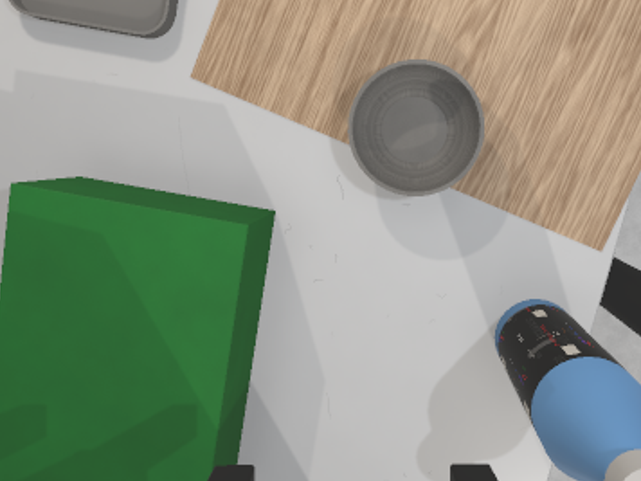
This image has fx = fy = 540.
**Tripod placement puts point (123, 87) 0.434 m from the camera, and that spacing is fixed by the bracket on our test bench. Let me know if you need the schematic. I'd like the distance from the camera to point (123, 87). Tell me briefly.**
The stated value is 0.434 m.

